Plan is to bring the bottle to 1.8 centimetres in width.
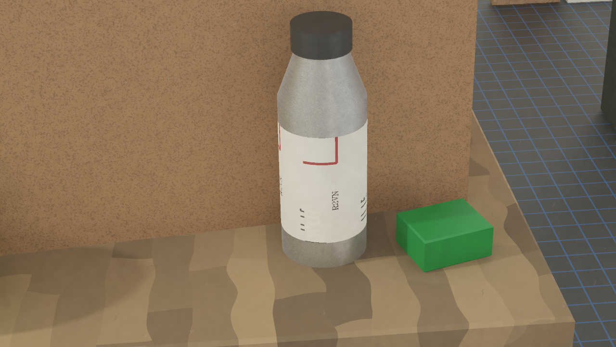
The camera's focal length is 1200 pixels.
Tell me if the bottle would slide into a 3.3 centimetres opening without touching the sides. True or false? false
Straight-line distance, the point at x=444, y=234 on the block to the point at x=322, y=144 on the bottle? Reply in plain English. Just about 8 centimetres.
